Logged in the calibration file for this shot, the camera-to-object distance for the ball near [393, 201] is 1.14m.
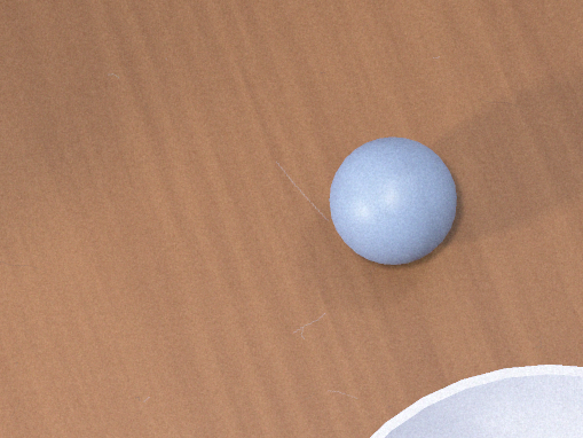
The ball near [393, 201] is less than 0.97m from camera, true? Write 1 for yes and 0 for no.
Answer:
0
